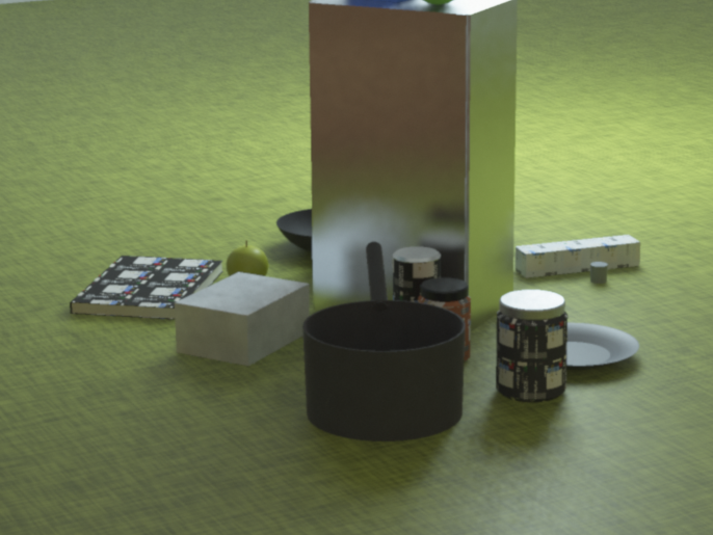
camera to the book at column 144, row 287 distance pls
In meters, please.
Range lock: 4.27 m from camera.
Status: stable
4.27 m.

